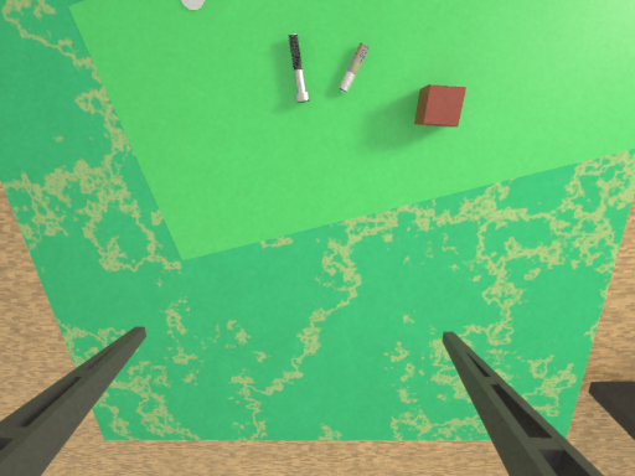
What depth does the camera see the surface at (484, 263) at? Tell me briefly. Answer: Maybe 375 mm.
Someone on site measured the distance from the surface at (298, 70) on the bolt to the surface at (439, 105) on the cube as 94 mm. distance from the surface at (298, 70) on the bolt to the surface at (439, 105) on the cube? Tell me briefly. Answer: 94 mm
